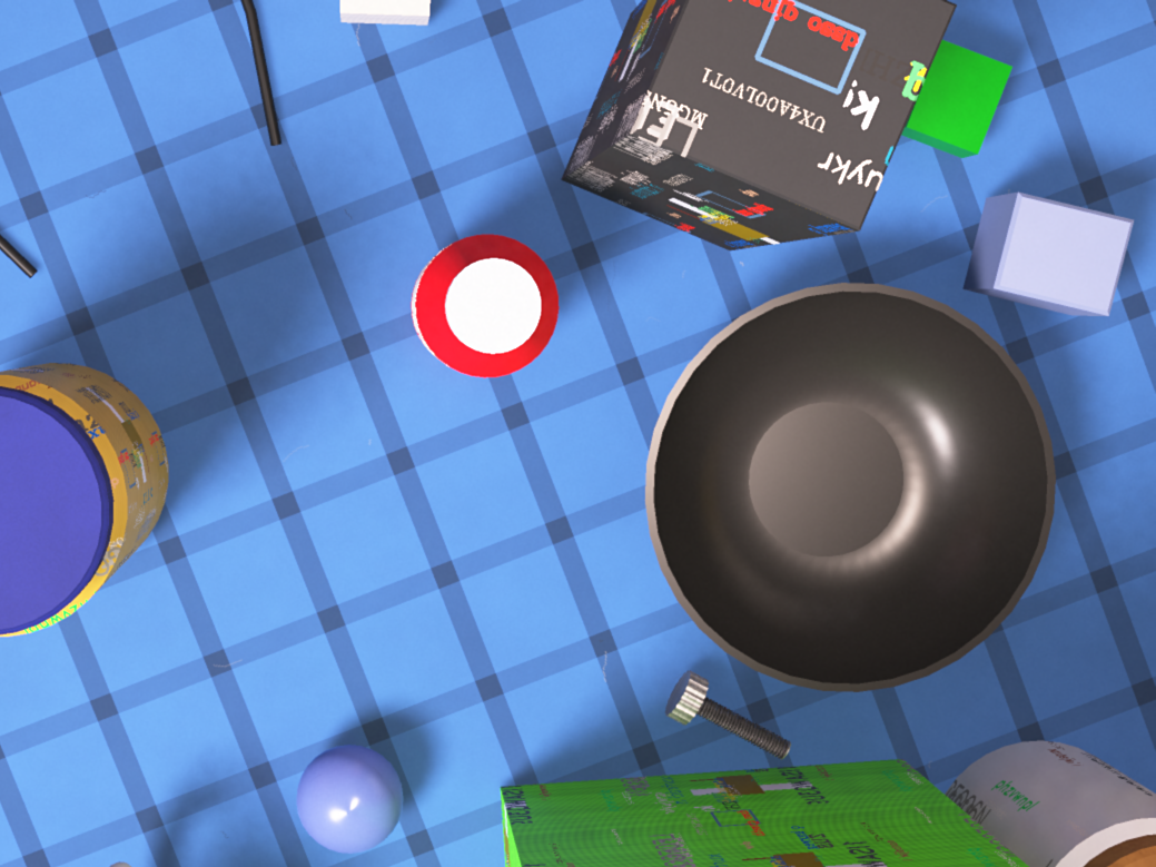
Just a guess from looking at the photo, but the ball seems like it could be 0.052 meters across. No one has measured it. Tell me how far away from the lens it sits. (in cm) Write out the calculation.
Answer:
Actual span ≈ 3.9 cm
Endpoints: (296, 799), (402, 799)
Apparent span = 402 - 296 = 106 px
Focal length ≈ 1960 px
Depth = focal length · actual span / apparent span = 1960 · 3.9 / 106 = 72.1 cm
